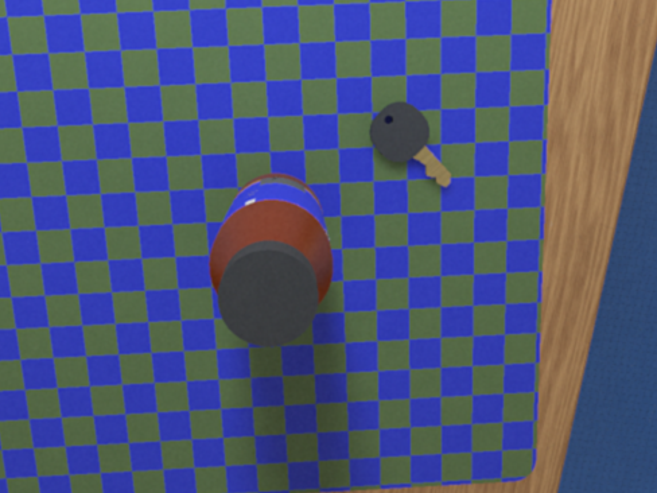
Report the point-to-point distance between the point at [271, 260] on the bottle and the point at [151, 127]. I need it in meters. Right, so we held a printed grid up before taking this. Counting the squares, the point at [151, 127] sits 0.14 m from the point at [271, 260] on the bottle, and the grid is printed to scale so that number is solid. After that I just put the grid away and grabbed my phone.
0.14 m
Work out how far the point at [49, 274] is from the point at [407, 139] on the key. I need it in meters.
approx. 0.178 m
